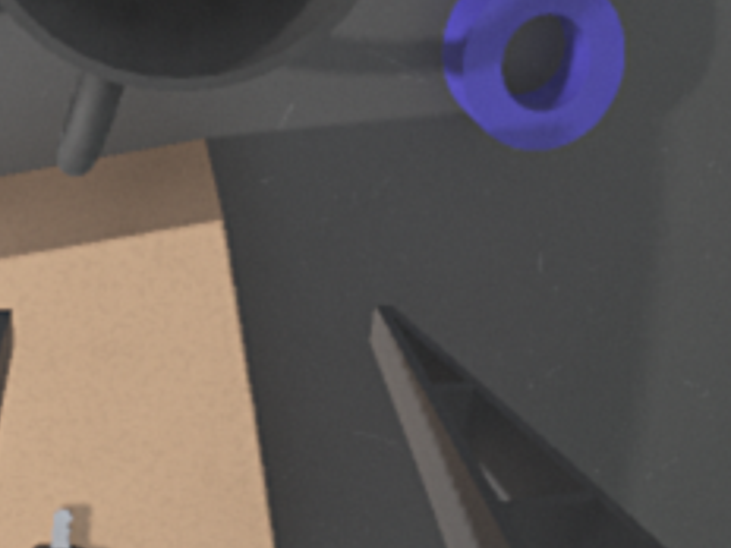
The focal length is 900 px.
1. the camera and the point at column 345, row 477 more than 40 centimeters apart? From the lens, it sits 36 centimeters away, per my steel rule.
no
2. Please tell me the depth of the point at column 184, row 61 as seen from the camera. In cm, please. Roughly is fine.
19 centimeters
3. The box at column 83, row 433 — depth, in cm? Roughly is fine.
25 centimeters
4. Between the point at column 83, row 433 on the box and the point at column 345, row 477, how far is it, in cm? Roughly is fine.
14 centimeters
